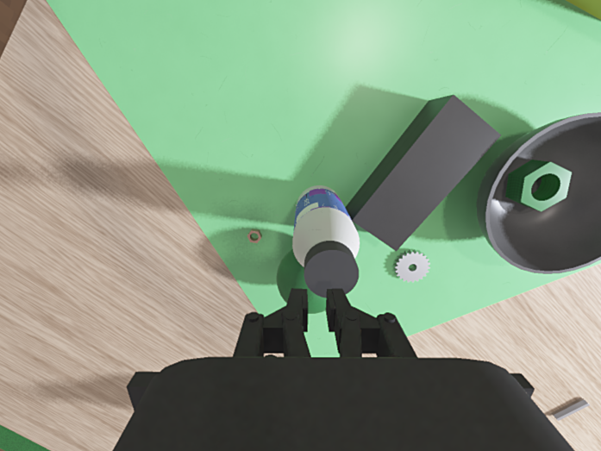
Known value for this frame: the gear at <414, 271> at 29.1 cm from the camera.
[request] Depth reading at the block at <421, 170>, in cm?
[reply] ~22.1 cm
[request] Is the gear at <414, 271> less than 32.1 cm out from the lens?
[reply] yes
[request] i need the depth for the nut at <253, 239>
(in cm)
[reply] ~28.5 cm
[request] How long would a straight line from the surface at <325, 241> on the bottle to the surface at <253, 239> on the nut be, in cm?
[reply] ~14.6 cm
